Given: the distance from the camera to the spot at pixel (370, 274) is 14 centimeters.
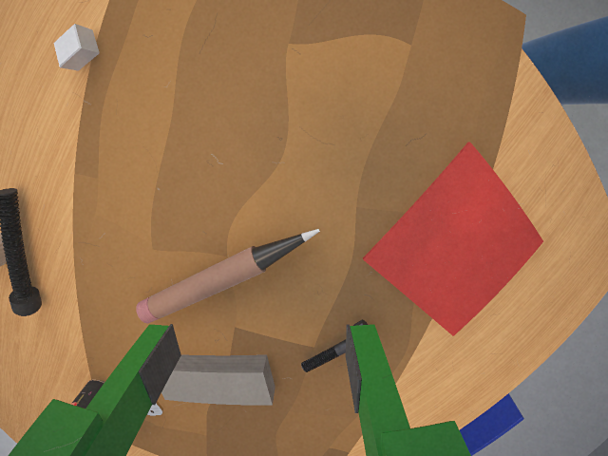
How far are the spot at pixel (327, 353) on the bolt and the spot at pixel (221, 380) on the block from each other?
Approximately 5.8 centimeters

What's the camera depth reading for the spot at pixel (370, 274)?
14 centimeters

